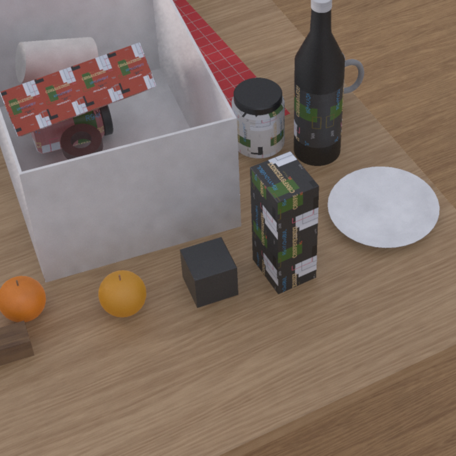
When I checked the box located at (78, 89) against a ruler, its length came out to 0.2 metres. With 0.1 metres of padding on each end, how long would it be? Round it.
0.4 metres
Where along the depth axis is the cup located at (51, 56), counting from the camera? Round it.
about 1.7 metres
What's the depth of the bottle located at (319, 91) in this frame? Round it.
about 1.7 metres
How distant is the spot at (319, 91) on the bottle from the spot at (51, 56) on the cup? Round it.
about 0.4 metres
